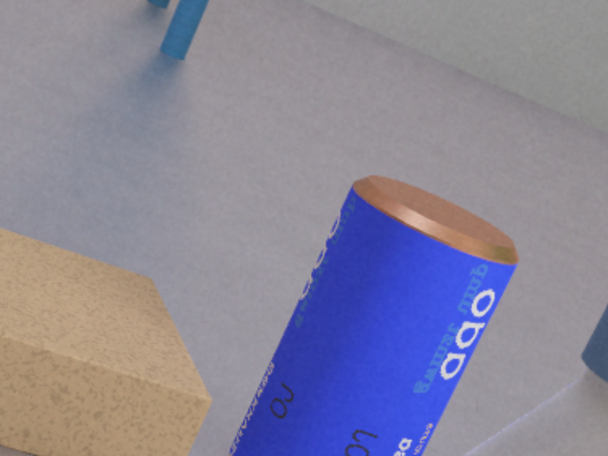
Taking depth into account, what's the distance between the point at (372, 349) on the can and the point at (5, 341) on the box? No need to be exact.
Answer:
Around 13 cm, point to point.
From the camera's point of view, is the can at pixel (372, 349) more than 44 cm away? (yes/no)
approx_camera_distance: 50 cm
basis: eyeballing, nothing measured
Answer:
yes
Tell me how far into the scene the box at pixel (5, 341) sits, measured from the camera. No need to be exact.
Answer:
49 cm or so.
